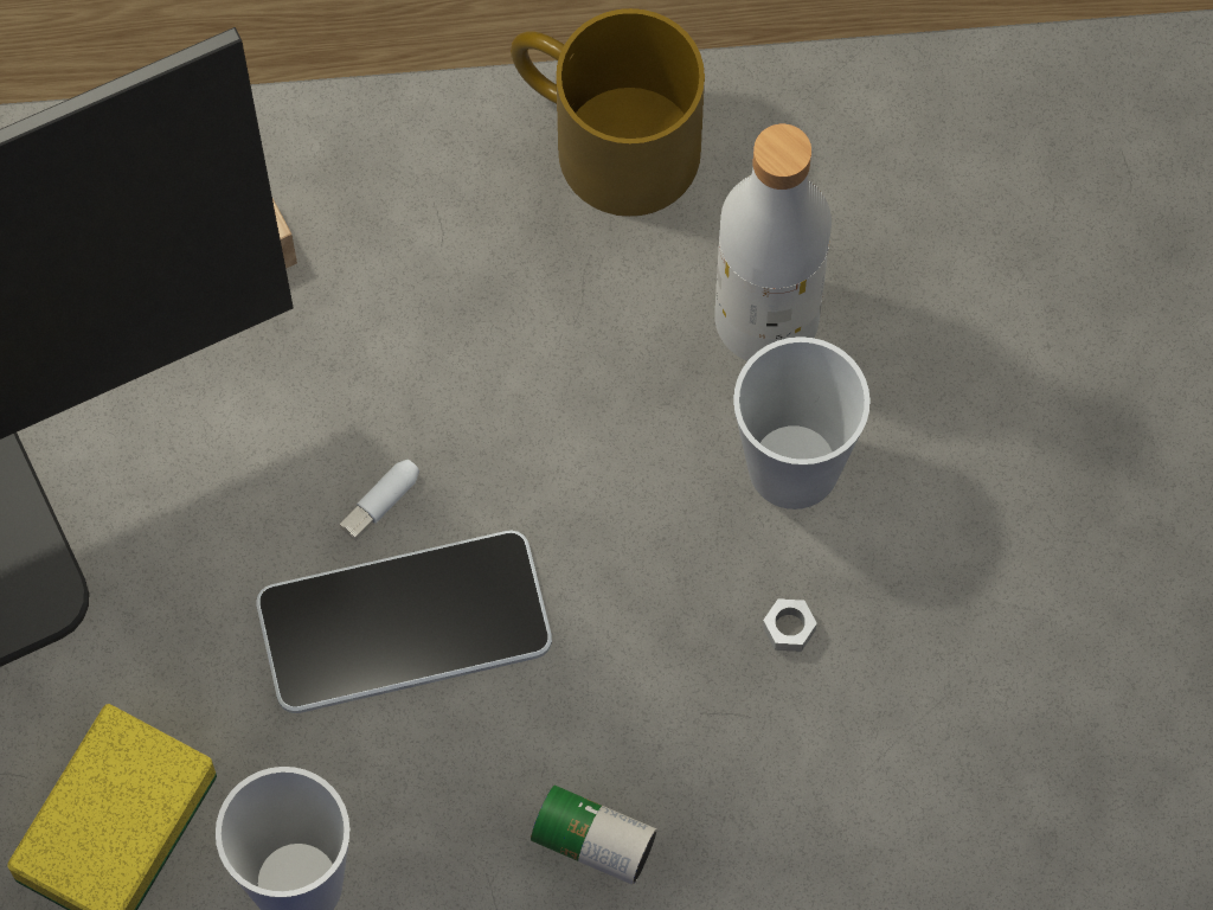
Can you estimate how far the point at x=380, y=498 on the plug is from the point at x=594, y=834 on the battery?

I get 23 cm.

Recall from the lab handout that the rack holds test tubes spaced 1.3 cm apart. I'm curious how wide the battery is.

Just about 3 cm.

